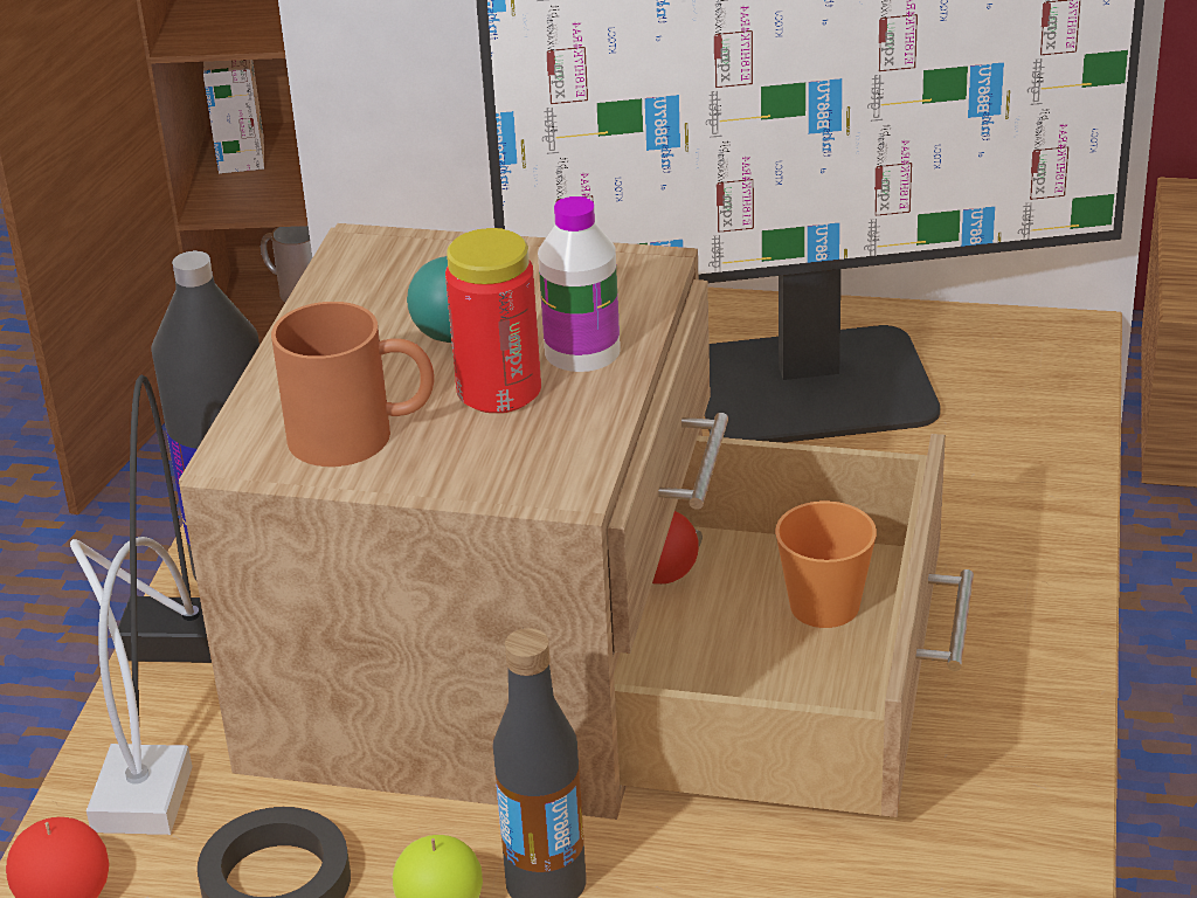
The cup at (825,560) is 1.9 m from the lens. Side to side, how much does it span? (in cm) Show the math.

Depth = 190.0 cm (given)
Edge pixels: (783, 572), (871, 555)
Apparent size = √((871 - 783)² + (572 - 555)²) = 90 px
Focal length ≈ 2350 px
True size = depth × apparent size / focal length = 190.0 × 90 / 2350 = 7.3 cm
